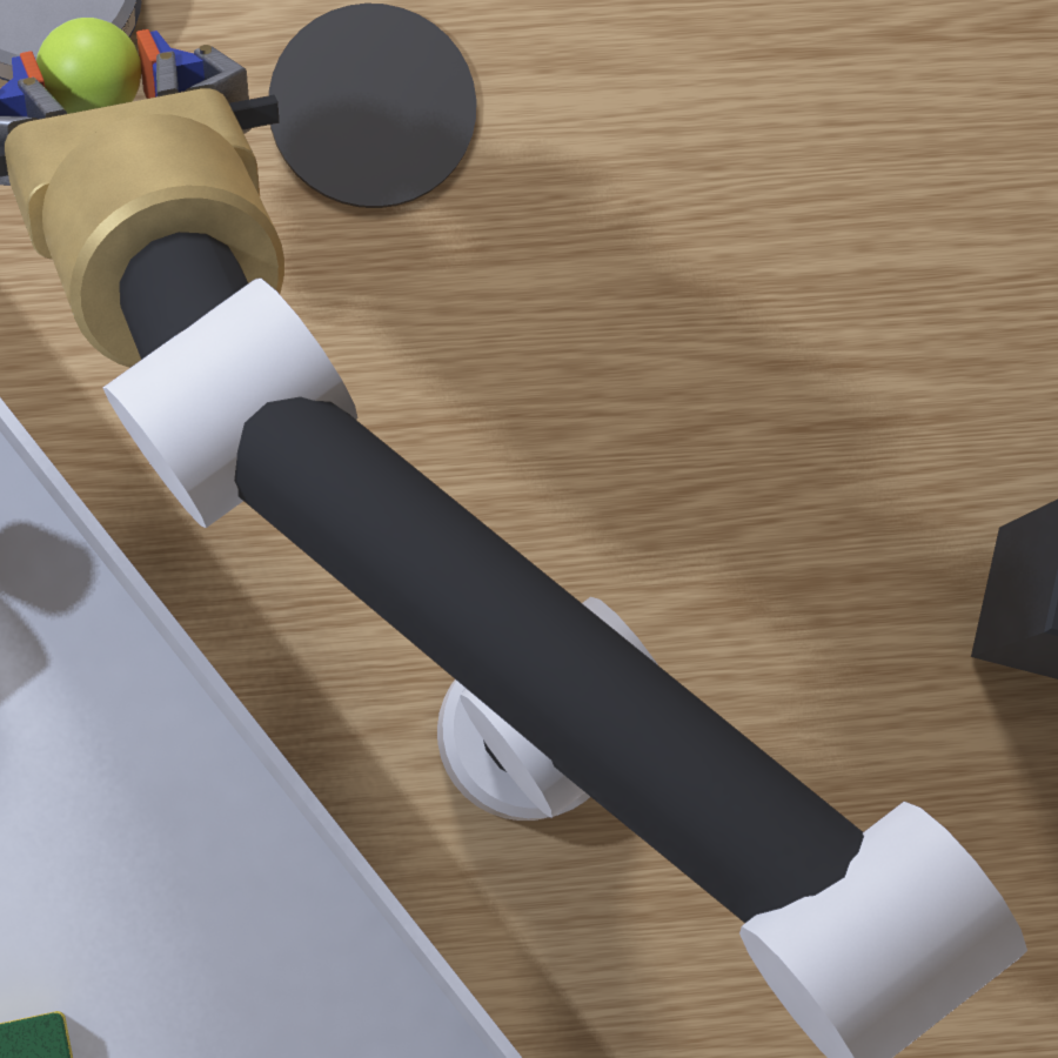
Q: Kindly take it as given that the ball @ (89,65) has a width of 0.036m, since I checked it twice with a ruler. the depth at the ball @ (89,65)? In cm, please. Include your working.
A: Physical span = 3.6 cm (as stated)
Edges: (41, 72), (137, 54)
Span in pixels = √((137 - 41)² + (72 - 54)²) = 98 px
Focal length ≈ 2860 px
Depth = focal length · physical span / span in pixels = 2860 · 3.6 / 98 = 105.1 cm
